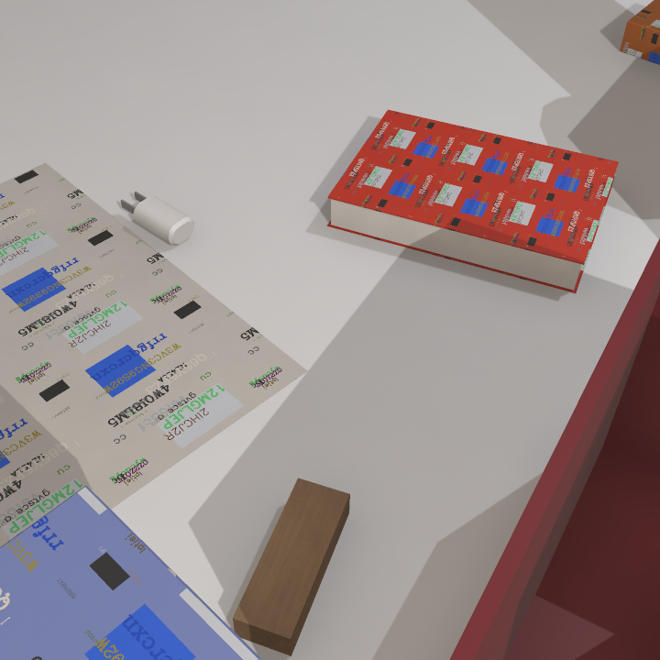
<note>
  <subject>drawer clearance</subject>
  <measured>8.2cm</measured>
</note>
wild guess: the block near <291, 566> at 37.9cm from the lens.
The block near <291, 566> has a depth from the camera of 43.6cm.
